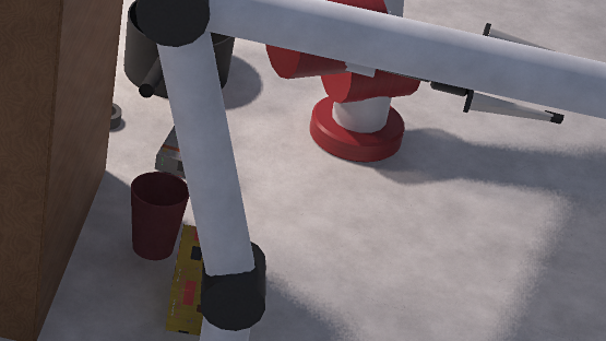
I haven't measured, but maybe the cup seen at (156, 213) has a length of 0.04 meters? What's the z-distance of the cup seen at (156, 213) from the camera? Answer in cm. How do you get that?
True size: about 11.7 cm
Edges: (159, 172), (159, 259)
Size in the image = 259 - 172 = 87 px
Focal length: about 1690 px
Distance = focal length * true size / size in the image = 1690 * 11.7 / 87 = 227.3 cm
